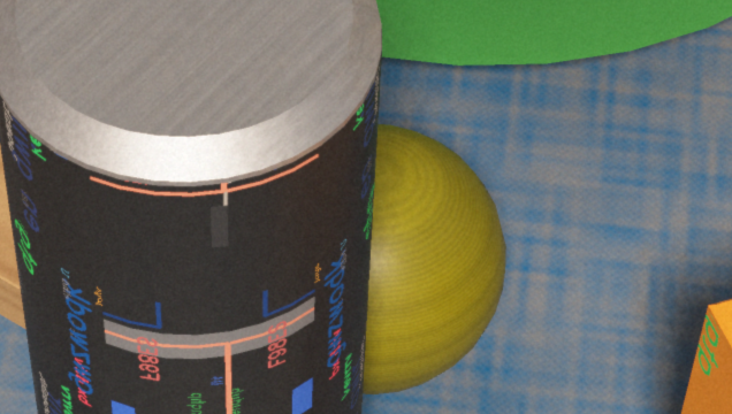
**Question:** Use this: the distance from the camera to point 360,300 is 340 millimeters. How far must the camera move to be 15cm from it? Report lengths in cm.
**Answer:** 19cm.

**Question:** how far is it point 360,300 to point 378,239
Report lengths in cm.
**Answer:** 5.3cm.

